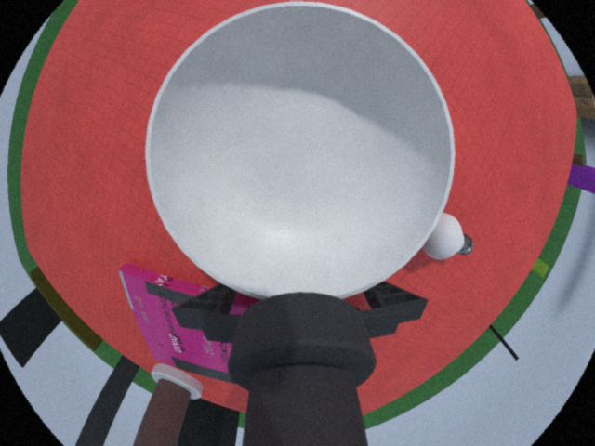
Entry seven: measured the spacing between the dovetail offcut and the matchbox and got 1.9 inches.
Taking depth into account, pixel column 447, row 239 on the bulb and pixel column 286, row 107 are 5.2 inches apart.
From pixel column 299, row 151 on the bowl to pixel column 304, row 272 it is 2.8 inches.
